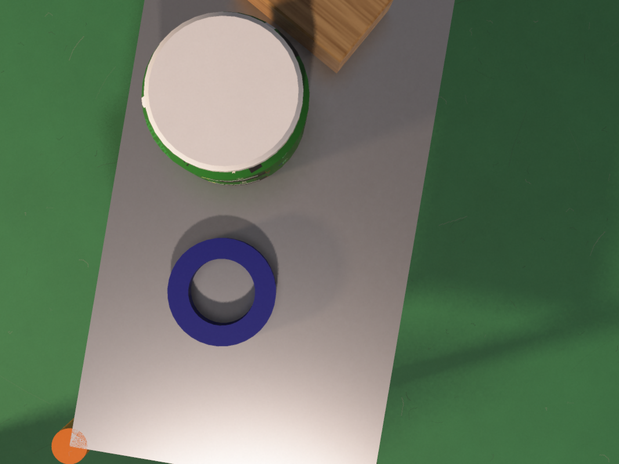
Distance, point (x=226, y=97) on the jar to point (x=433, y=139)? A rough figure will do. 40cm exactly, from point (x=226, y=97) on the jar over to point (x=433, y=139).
Straight line: 40cm.

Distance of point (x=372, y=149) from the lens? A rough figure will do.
The depth is 49cm.

